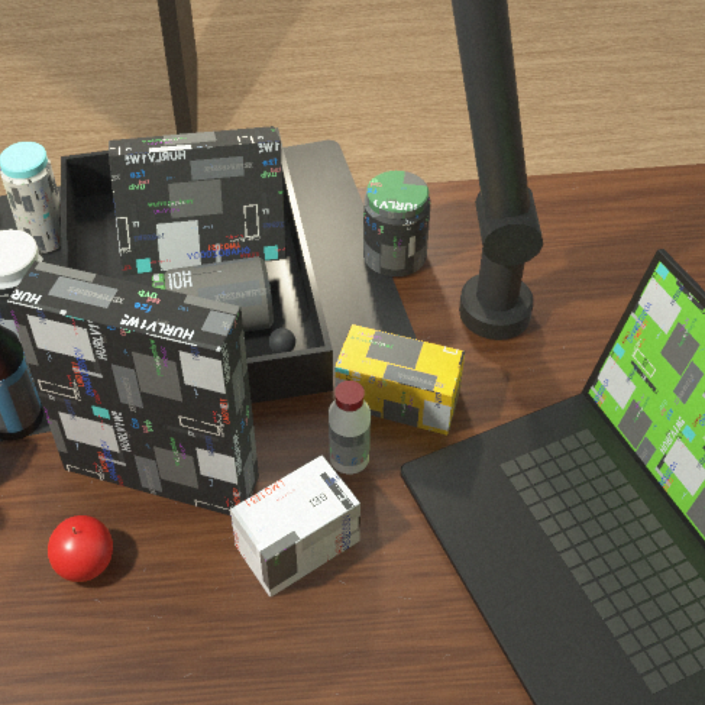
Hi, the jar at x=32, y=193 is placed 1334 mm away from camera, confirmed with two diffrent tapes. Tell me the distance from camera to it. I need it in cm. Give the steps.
Depth ≈ 133.4 cm (as stated)
There's nothing to calculate: the depth is 133.4 cm.
